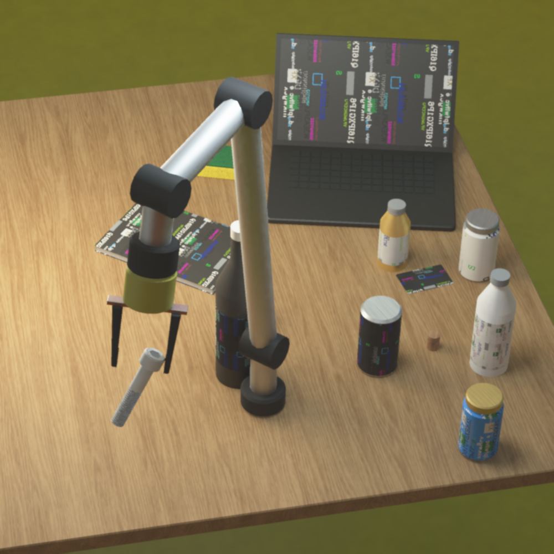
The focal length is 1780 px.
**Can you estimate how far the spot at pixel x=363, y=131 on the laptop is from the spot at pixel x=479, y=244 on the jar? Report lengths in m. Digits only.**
0.43

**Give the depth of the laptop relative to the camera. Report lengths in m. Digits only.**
3.31

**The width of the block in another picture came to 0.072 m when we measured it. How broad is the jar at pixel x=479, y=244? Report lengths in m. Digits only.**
0.06

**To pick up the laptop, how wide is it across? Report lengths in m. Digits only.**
0.34

